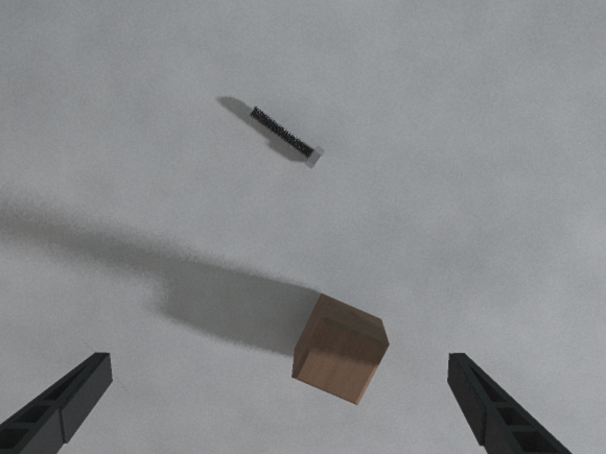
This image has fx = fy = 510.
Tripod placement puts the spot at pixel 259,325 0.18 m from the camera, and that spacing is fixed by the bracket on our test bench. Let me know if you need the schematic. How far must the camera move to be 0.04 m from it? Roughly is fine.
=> That would be 0.14 m.
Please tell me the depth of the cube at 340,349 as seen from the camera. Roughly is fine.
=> It's 0.16 m away.
